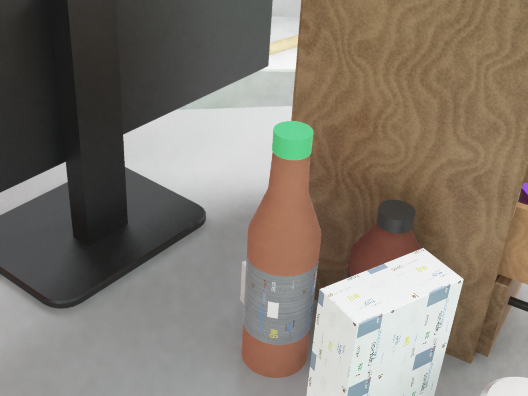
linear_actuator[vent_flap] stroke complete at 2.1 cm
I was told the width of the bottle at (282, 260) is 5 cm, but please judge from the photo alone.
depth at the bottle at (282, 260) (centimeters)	60.7
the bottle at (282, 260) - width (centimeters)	5.9
